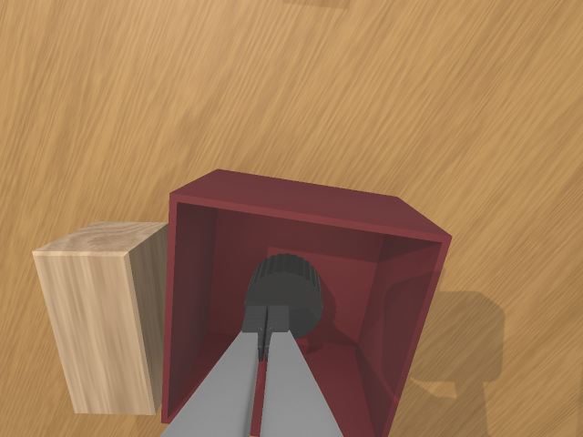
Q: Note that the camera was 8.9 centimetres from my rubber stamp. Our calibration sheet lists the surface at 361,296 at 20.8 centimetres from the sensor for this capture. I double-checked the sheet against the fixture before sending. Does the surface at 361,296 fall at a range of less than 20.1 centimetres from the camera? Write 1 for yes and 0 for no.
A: 0
